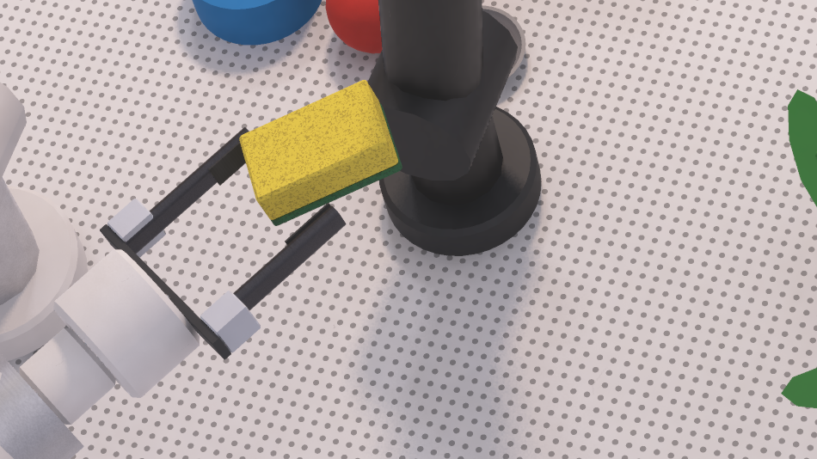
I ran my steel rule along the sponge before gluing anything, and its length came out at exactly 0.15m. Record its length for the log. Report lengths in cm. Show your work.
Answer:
Actual span ~ 15.0 cm (given)
Answer: 15.0 cm
